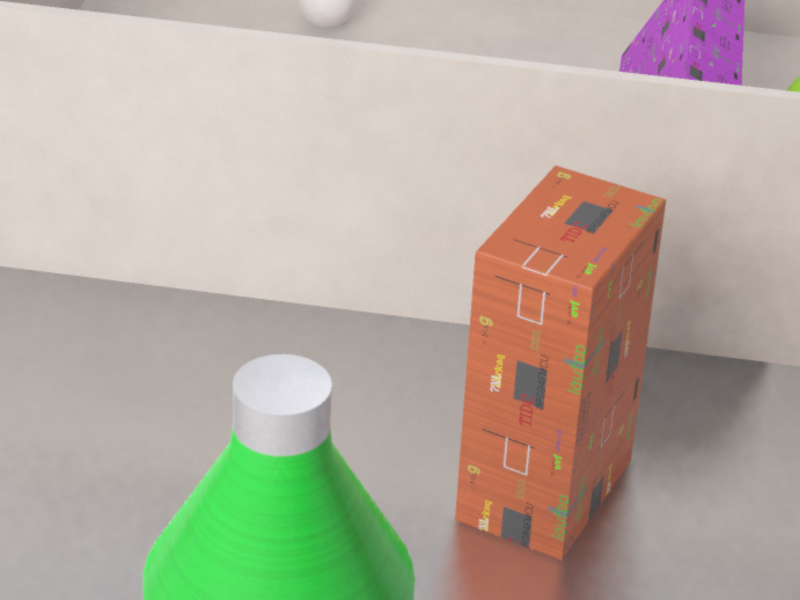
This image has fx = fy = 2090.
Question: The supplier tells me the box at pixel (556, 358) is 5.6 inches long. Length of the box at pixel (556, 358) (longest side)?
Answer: 5.6 inches

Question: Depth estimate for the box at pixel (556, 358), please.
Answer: About 29 inches

